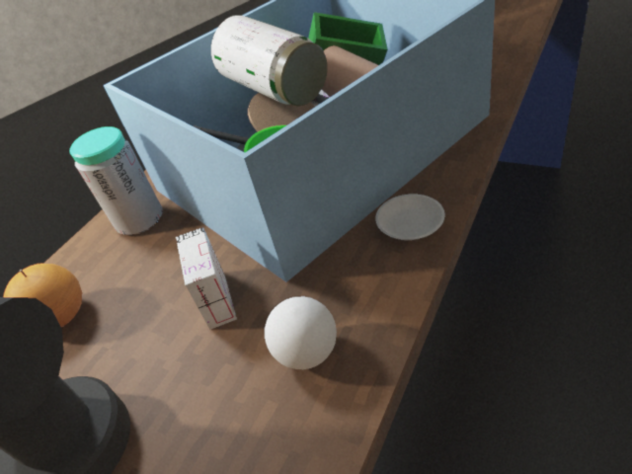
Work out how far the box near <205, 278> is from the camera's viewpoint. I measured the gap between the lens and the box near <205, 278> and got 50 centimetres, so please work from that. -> 50 centimetres
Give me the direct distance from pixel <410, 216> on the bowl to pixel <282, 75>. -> about 22.3 centimetres
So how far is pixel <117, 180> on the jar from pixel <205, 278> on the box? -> about 22 centimetres
